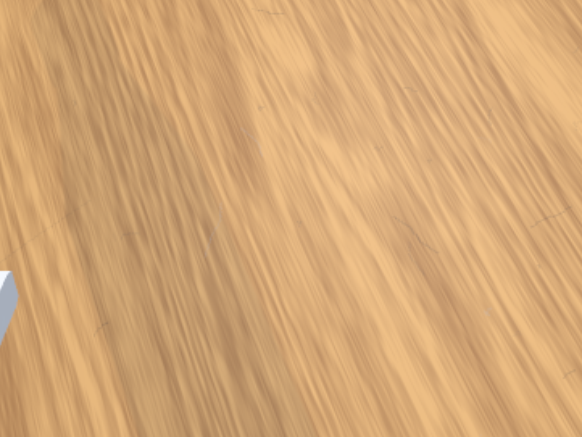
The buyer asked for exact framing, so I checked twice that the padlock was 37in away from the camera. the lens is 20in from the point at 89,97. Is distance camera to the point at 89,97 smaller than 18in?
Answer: nope
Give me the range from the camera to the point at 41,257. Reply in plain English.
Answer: In camera coordinates, the point at 41,257 has a depth of 18in.
